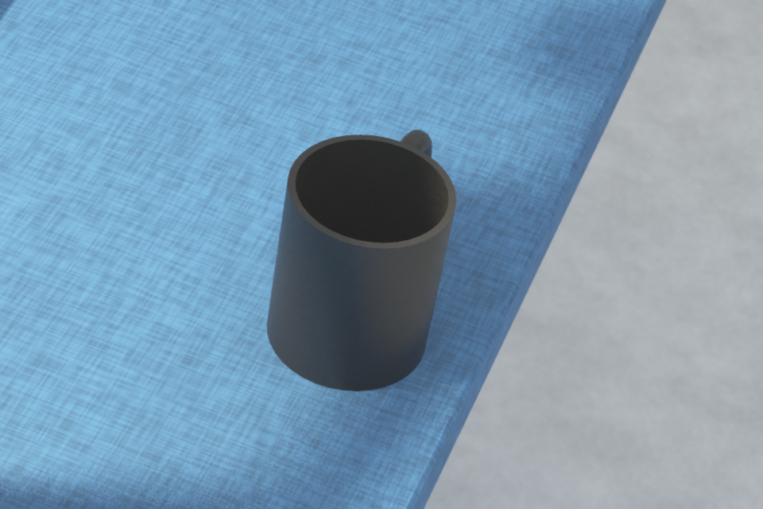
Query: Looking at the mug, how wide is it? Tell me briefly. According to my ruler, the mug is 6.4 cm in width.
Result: It's 6.4 cm, as stated.
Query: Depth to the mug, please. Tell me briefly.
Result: That's 85.9 cm.
